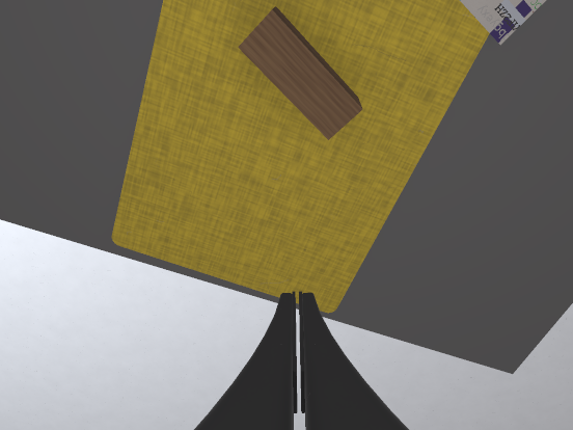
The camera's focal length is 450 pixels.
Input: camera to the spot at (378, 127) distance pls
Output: 37 centimeters.
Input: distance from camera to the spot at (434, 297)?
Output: 45.2 centimeters.
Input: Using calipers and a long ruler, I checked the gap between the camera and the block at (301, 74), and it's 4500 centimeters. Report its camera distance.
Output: 4500 centimeters can't be right. It looks like about 31.7 centimeters.
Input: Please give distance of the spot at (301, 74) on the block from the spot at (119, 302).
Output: 158.1 centimeters.
